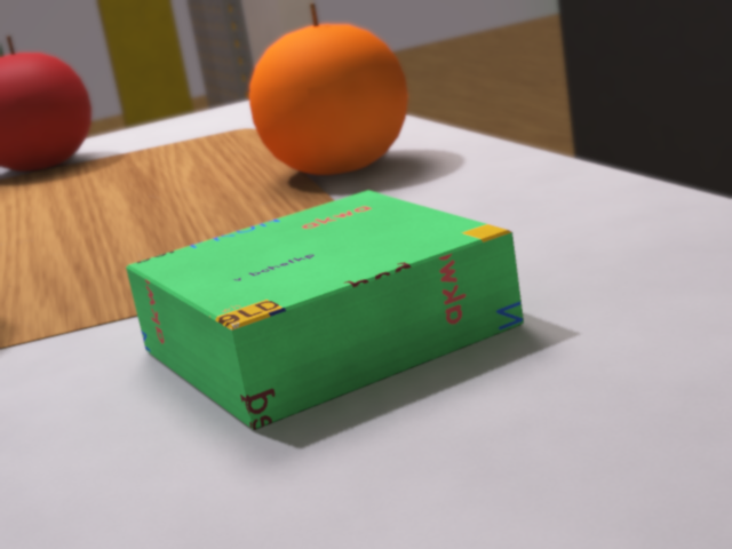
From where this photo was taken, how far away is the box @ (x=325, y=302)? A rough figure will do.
~0.3 m

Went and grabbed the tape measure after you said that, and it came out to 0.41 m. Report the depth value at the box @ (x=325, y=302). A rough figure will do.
0.41 m

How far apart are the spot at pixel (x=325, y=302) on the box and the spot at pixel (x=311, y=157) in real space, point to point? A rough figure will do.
~0.3 m

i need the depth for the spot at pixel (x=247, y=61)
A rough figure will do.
~4.95 m

